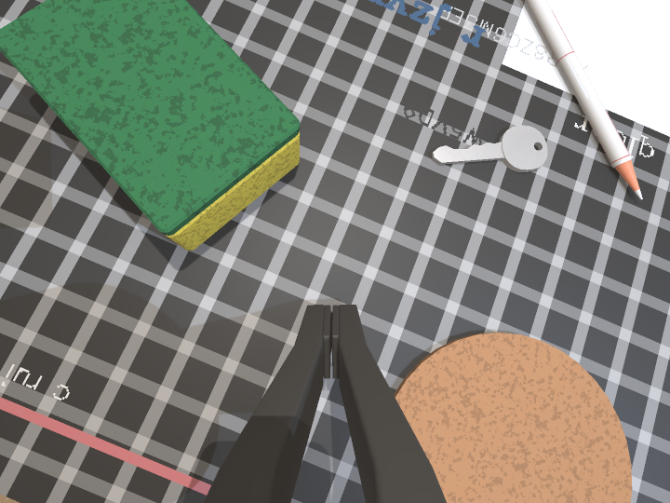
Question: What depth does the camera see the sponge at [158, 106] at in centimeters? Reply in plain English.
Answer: Its depth is about 14 centimeters.

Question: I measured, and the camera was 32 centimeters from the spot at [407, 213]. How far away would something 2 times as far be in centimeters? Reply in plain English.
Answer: Going by the figure you gave, it's 64 centimeters.

